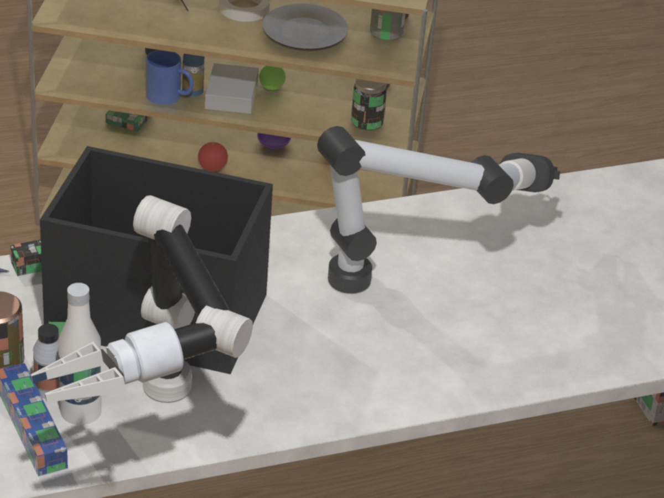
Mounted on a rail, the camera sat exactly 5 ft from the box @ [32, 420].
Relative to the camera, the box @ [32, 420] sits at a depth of 5 ft.
